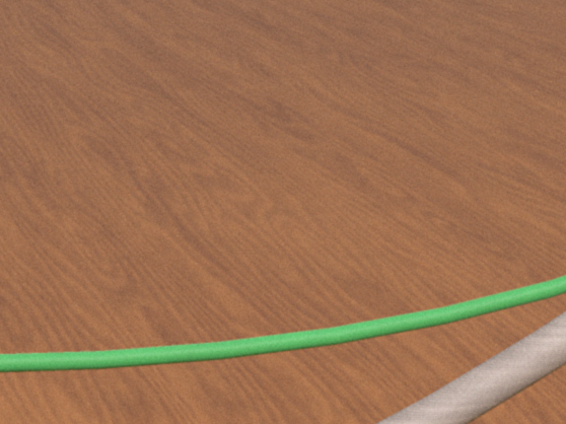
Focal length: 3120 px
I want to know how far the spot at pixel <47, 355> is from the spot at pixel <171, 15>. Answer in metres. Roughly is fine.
About 2.74 metres
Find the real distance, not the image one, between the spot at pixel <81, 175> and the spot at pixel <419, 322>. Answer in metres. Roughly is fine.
About 1.65 metres
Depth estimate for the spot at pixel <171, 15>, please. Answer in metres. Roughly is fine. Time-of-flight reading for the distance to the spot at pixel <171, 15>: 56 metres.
Roughly 3.33 metres. The 56 metres figure must have the wrong number or unit.
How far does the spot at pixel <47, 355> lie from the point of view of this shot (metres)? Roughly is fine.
About 0.6 metres
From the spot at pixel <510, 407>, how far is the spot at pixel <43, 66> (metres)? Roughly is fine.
About 1.4 metres
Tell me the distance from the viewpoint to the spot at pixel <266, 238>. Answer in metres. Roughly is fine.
About 2.02 metres
